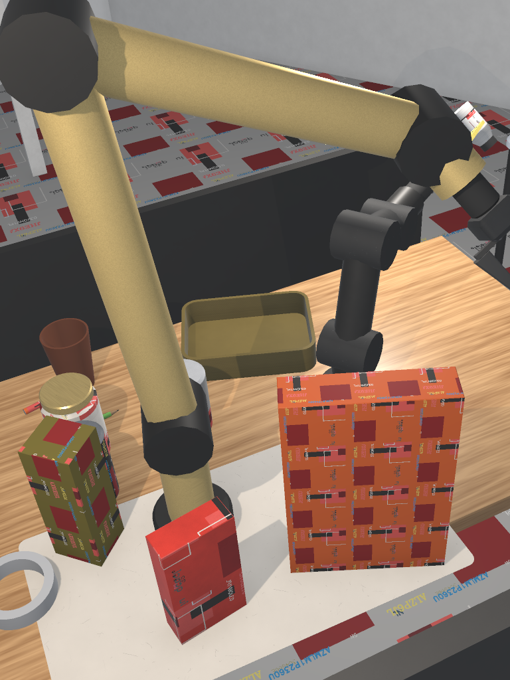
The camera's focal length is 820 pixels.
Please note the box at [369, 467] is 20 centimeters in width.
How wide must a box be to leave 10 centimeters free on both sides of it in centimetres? 40 centimeters
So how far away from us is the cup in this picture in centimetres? Approx. 131.7 centimeters
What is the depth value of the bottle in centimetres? Approx. 149.8 centimeters
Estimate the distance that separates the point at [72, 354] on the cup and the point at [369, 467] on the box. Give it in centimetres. Approx. 57.6 centimeters
